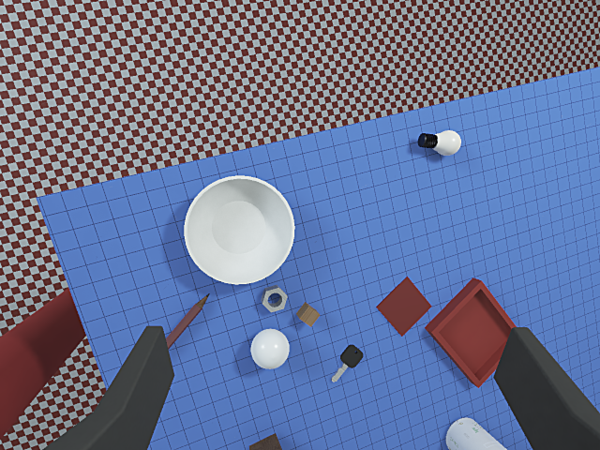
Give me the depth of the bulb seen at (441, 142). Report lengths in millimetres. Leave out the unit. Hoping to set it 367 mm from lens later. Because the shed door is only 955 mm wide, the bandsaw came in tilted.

427

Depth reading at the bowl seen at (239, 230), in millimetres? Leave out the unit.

402

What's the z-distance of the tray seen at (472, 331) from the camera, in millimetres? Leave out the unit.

493

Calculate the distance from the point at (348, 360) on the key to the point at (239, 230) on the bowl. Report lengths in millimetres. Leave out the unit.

212

